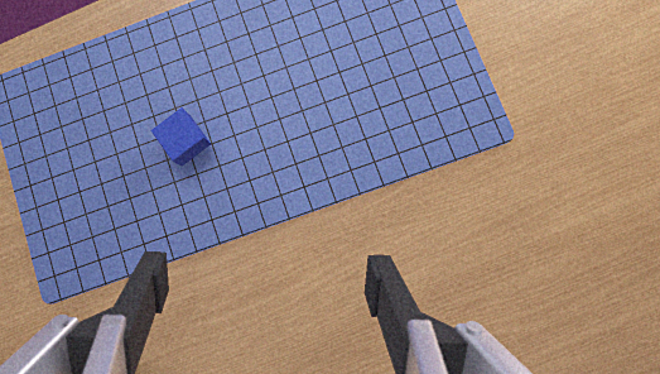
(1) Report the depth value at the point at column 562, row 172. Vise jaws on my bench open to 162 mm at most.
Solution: approximately 424 mm
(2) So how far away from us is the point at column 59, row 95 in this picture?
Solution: approximately 408 mm
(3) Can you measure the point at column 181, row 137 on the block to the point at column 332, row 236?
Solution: approximately 149 mm
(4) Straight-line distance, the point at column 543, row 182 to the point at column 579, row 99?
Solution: approximately 76 mm
